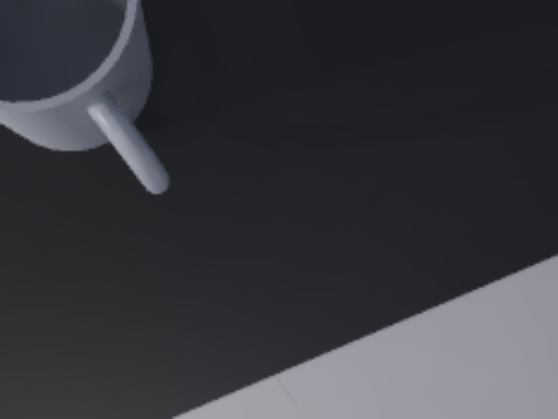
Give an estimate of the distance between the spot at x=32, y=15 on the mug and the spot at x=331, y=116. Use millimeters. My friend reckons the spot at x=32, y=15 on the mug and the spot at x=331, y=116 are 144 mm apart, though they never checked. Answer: 145 mm
